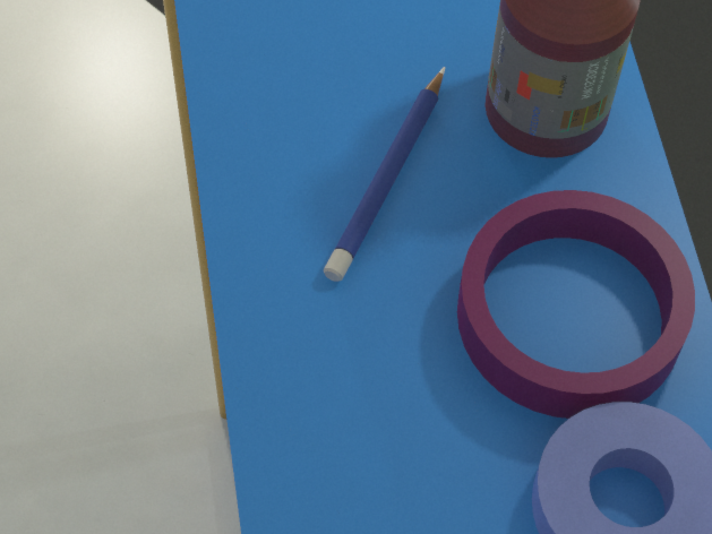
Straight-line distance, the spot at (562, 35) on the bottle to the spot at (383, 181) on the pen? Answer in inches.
Approx. 4.1 inches

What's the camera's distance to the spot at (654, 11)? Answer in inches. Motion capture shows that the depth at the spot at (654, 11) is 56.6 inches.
56.6 inches

